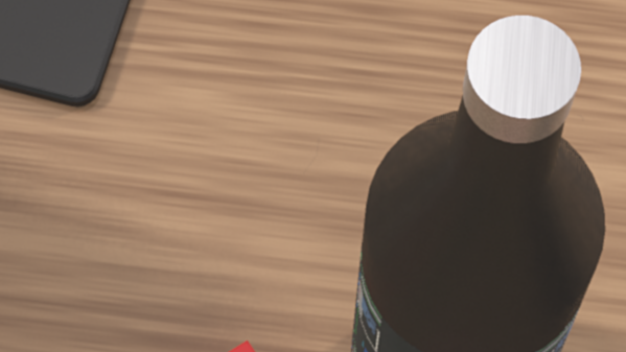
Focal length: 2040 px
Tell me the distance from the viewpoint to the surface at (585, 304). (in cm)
83.2 centimeters.
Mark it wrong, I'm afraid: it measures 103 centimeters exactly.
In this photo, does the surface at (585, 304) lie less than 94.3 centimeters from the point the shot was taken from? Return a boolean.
False
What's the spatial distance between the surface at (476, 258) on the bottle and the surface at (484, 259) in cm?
0.3 centimeters.
